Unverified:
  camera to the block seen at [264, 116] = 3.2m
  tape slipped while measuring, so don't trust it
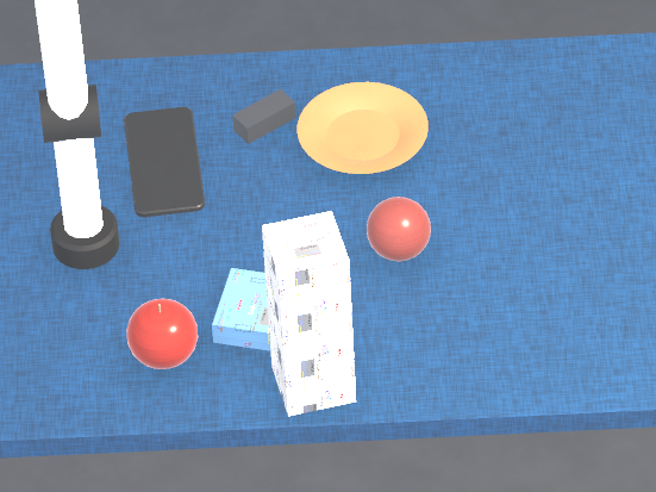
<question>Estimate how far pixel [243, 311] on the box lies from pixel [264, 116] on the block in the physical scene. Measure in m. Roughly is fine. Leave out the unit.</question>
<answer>0.3</answer>
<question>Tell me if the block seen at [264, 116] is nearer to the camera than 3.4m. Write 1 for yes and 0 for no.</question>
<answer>0</answer>
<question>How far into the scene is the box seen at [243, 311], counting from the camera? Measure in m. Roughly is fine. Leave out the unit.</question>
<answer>3.9</answer>
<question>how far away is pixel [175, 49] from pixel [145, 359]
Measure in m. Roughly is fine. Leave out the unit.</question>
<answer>1.4</answer>
